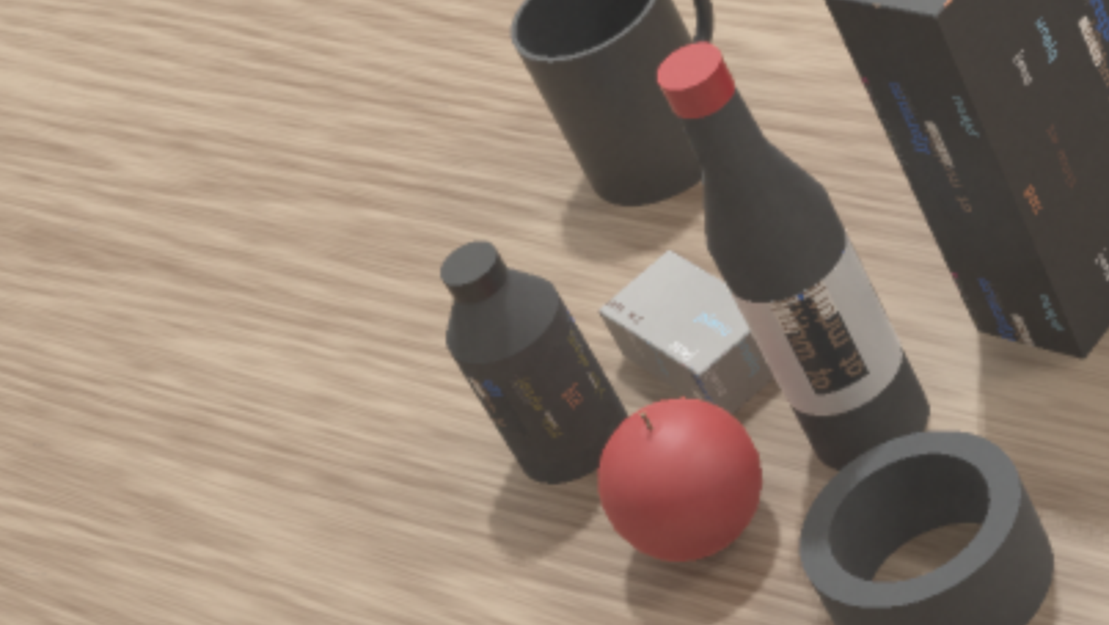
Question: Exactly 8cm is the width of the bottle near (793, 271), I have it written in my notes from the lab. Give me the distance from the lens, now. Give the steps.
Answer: True span ≈ 8.0 cm (given)
Edges: (723, 279), (841, 220)
Span in the image = sqrt((841 - 723)^2 + (279 - 220)^2) = 132 px
Focal length ≈ 3300 px
Depth = focal length * true span / span in the image = 3300 * 8.0 / 132 = 200.0 cm
